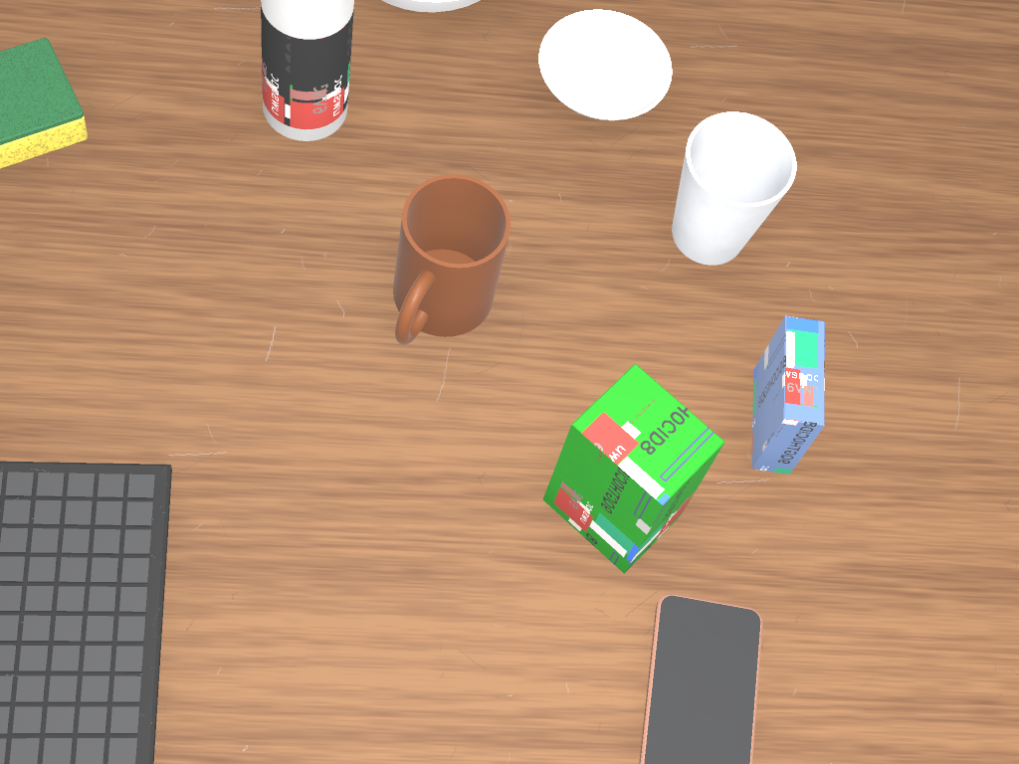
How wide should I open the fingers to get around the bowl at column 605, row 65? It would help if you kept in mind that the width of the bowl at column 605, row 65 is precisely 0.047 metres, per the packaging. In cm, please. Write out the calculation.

Actual size = 4.7 cm (given)
There's nothing to calculate: the width is 4.7 cm.
